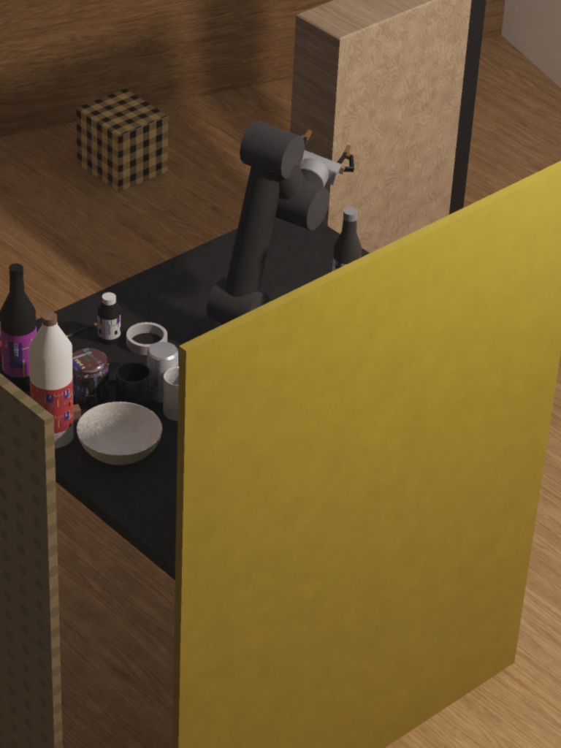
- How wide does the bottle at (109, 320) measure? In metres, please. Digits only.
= 0.05
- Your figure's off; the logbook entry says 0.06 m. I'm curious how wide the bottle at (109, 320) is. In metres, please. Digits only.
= 0.06
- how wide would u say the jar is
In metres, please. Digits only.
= 0.09
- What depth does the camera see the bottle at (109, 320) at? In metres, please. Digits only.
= 6.03
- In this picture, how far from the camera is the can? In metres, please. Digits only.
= 5.81
